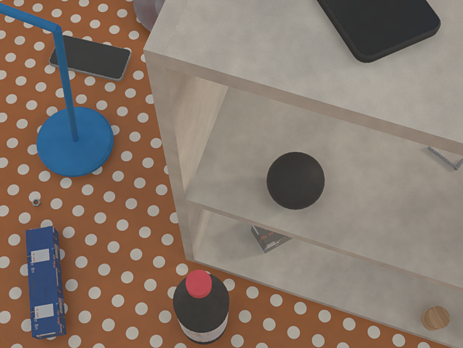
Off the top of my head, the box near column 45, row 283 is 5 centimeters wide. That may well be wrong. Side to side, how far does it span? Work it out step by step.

Depth ~ 91.6 cm
Opposite edges: (28, 284), (61, 281)
Size in the image = sqrt((61 - 28)**2 + (284 - 281)**2) = 33 px
Focal length ~ 560 px
Real size = depth * size in the image / focal length = 91.6 * 33 / 560 = 5.4 cm
